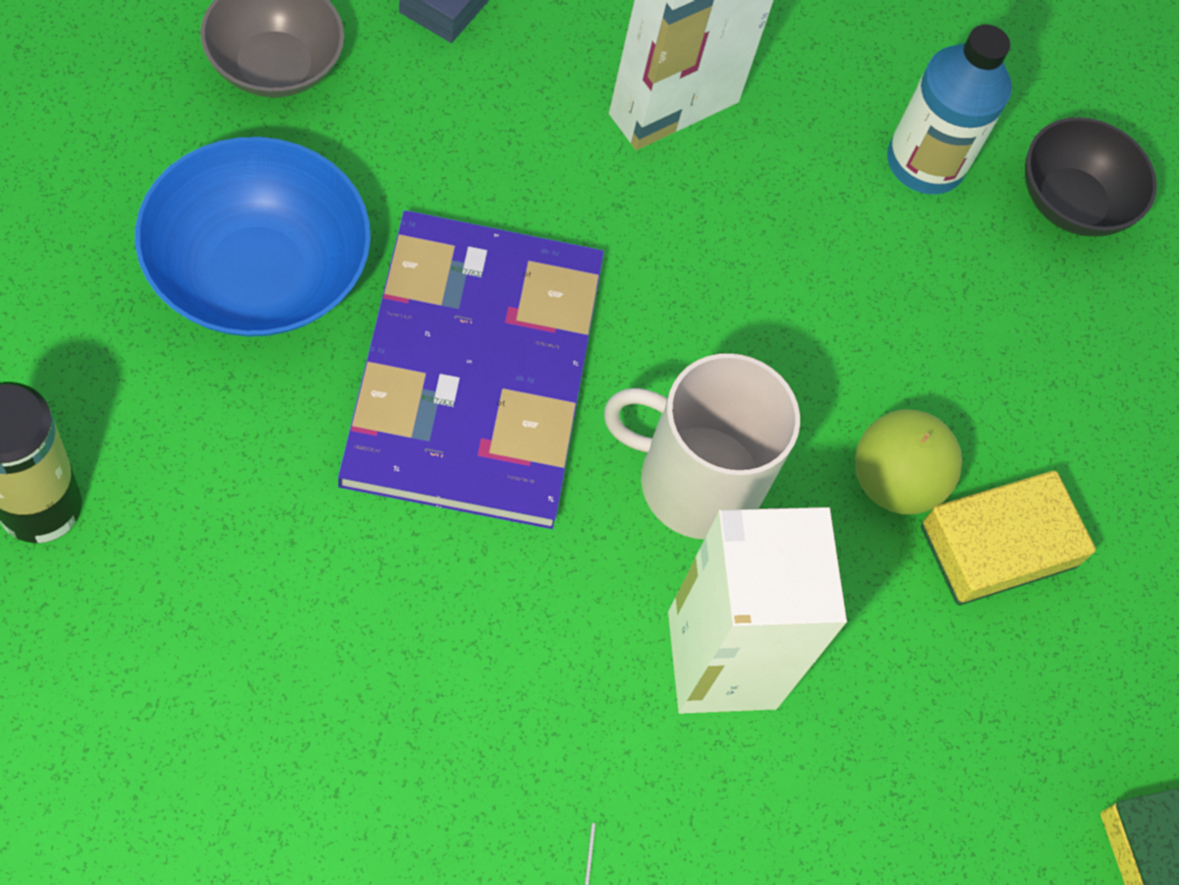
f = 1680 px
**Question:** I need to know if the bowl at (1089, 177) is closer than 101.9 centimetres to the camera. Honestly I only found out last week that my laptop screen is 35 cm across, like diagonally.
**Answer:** no

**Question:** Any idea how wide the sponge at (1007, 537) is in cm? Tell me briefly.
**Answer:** The sponge at (1007, 537) measures 6.8 centimetres across.

